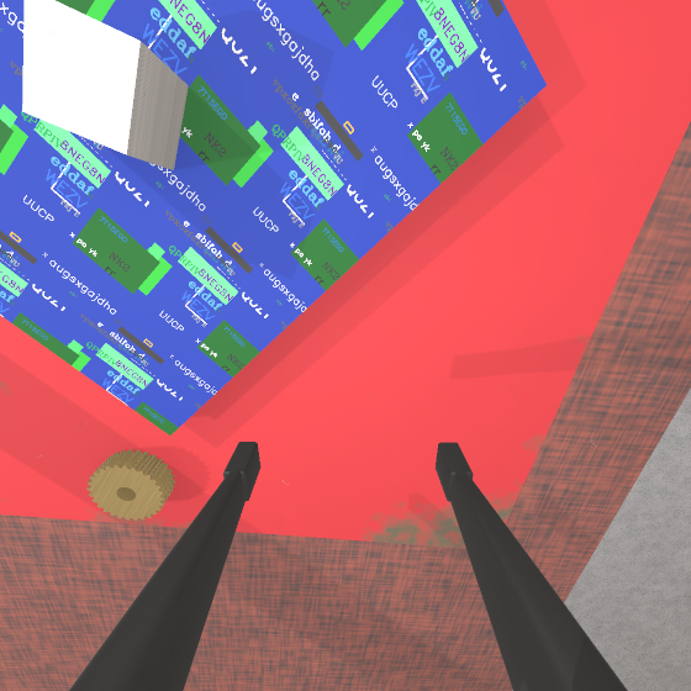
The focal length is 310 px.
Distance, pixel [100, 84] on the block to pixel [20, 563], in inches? 10.7 inches
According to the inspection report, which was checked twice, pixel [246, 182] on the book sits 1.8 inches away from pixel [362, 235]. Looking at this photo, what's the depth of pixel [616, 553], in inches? 63.5 inches
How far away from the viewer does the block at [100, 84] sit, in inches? 3.1 inches
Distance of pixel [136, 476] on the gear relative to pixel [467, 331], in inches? 7.1 inches
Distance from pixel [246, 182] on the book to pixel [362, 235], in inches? 1.8 inches
